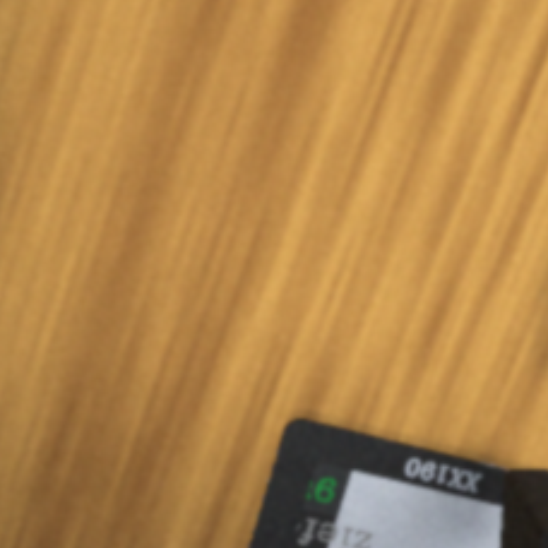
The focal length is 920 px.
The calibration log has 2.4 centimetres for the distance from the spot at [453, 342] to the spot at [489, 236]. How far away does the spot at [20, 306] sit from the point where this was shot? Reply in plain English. The depth is 19.2 centimetres.
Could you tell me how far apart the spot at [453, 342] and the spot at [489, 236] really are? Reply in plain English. It's 2.4 centimetres.
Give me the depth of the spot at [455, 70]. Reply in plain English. It's 18.4 centimetres away.
